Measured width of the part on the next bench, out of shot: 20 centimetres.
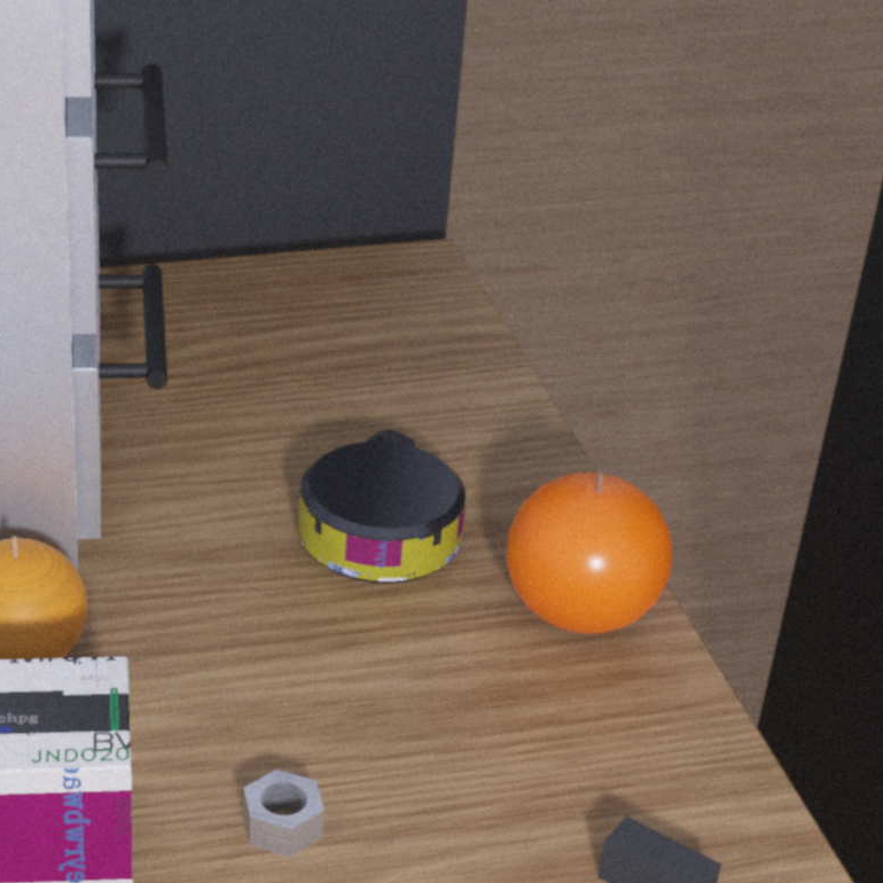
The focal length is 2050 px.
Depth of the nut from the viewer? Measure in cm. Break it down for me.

True size ≈ 3.4 cm
Opposite edges: (243, 813), (323, 813)
Apparent size = 323 - 243 = 80 px
Distance from the camera = focal length * true size / apparent size = 2050 * 3.4 / 80 = 87.1 cm
